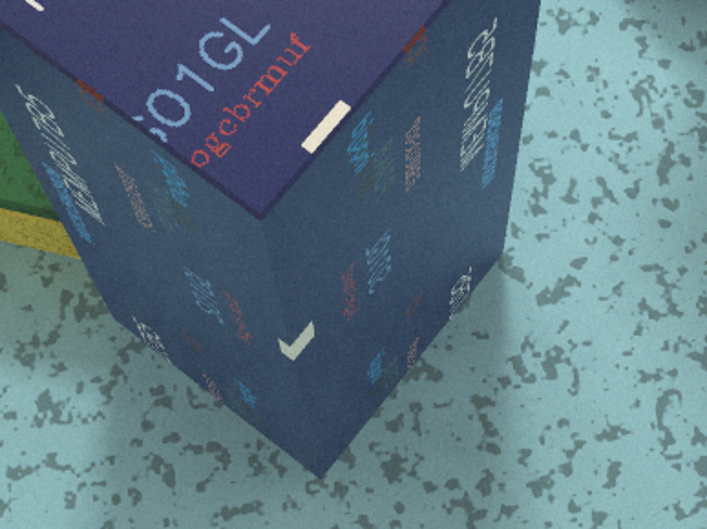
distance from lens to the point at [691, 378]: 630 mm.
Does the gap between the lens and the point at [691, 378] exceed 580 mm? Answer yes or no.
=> Yes
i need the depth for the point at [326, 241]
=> Measured from the camera, the point at [326, 241] is 427 mm away.
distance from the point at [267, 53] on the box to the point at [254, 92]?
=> The segment joining the point at [267, 53] on the box and the point at [254, 92] has a length of 9 mm.
